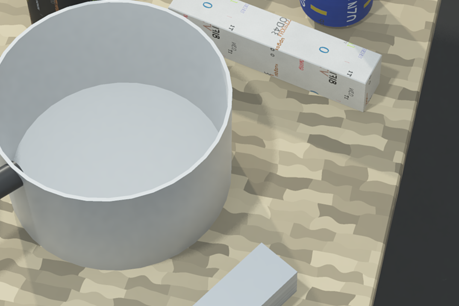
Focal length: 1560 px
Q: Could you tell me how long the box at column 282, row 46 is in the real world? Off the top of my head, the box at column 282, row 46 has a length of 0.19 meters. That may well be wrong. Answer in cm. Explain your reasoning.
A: Depth ≈ 139.2 cm
Edges: (170, 4), (377, 85)
Size in pixels = √((377 - 170)² + (85 - 4)²) = 222 px
Actual size = depth · size in pixels / focal length = 139.2 · 222 / 1560 = 19.8 cm
